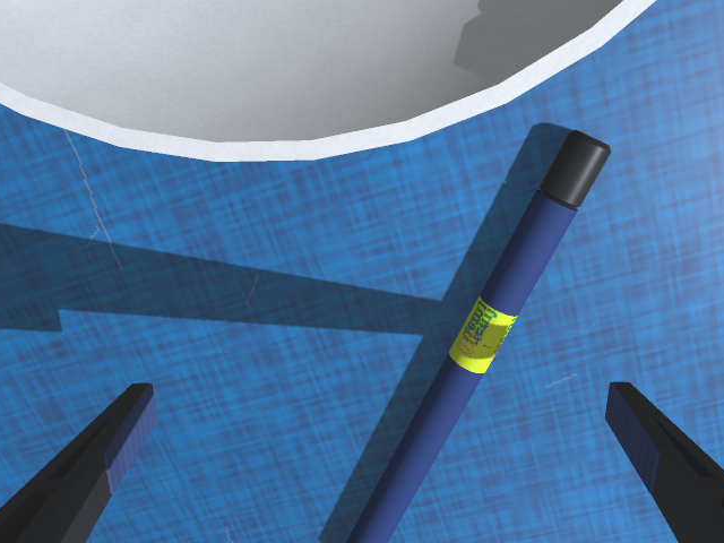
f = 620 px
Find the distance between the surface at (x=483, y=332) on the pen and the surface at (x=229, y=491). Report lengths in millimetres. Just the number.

82

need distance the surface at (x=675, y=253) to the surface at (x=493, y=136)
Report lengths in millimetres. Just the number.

49

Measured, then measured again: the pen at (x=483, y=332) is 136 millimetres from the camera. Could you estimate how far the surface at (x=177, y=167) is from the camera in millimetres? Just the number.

137

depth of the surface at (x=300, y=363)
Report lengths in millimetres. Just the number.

152

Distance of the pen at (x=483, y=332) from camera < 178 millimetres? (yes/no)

yes

